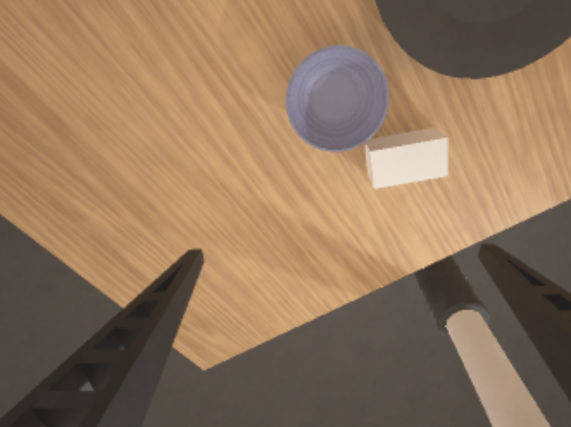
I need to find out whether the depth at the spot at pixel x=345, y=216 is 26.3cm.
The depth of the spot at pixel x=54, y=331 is 183.6cm.
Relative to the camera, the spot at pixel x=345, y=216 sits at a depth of 46.5cm.
